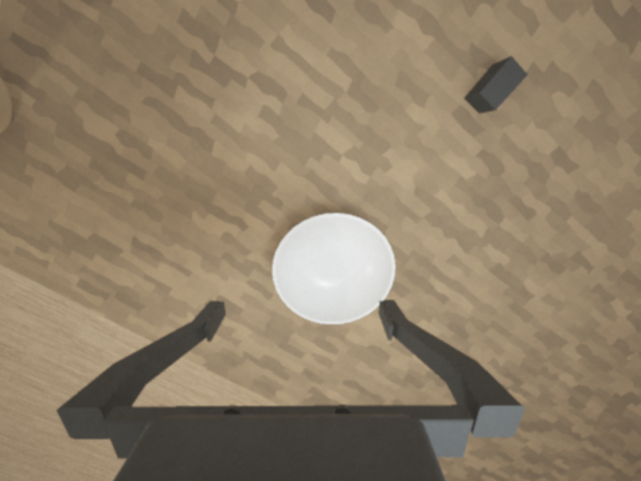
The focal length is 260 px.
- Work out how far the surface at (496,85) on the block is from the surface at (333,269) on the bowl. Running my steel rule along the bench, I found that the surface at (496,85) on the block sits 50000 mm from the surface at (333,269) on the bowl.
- I think there's been a mix-up: it looks like 275 mm, not 50000 mm.
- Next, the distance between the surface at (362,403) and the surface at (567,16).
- 588 mm
